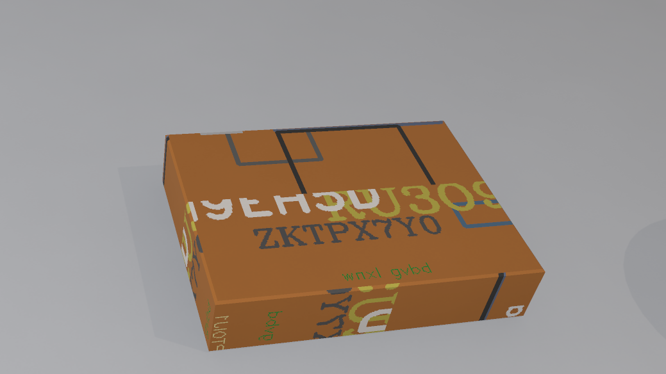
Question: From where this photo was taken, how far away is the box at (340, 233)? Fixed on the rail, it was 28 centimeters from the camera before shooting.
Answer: 28 centimeters

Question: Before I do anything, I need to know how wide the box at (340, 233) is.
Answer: 11.1 centimeters

